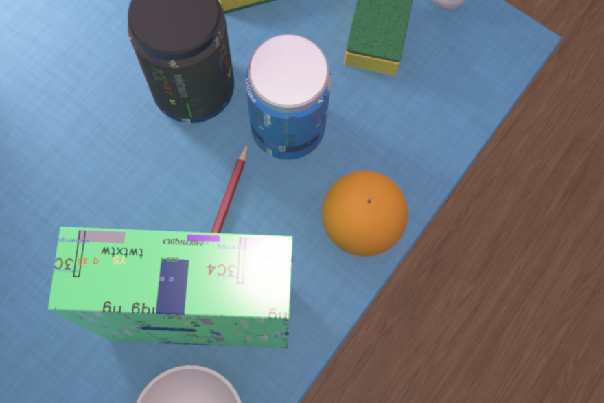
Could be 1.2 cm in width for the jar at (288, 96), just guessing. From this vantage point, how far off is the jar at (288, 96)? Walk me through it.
Physical size ≈ 7.2 cm
Opposite edges: (247, 97), (329, 97)
Size in the image = 329 − 247 = 82 px
Focal length ≈ 770 px
Depth = focal length × physical size ÷ size in the image = 770 × 7.2 ÷ 82 = 67.6 cm
